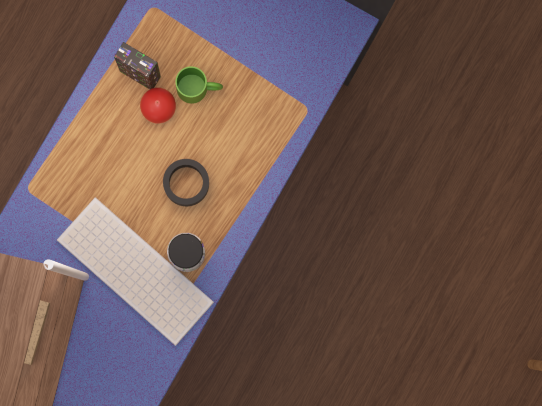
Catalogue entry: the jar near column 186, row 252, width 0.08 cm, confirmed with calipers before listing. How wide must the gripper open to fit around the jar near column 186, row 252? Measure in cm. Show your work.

0.08 cm can't be right, so I'll go by the picture.
Depth ≈ 280.6 cm
Edge pixels: (167, 252), (205, 252)
Span in pixels = 205 - 167 = 38 px
Focal length ≈ 1300 px
True span = depth × span in pixels / focal length = 280.6 × 38 / 1300 = 8.2 cm
